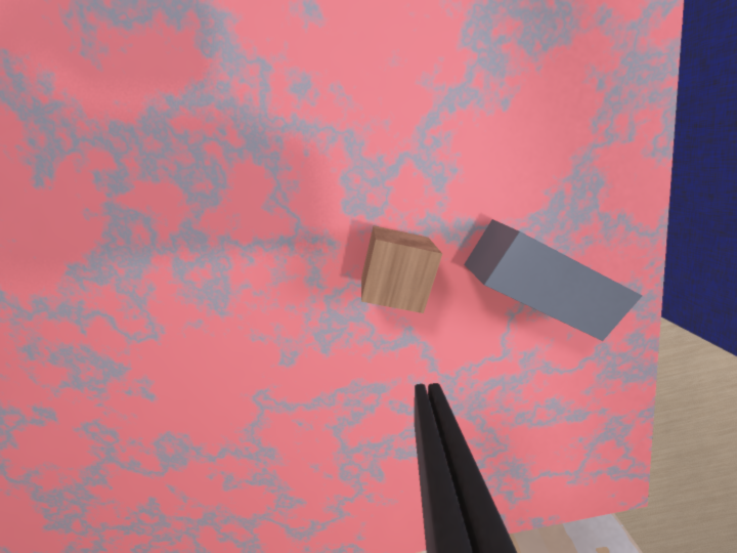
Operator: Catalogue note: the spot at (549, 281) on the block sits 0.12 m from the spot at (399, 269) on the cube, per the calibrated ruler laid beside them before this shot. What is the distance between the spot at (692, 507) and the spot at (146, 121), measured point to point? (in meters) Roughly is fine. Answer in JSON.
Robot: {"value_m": 3.49}
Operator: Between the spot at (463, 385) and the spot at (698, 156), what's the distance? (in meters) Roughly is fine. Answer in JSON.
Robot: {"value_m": 0.67}
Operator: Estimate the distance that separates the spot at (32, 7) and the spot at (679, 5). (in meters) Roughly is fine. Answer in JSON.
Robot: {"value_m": 0.46}
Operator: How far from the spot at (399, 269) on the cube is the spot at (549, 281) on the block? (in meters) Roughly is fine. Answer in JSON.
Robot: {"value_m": 0.12}
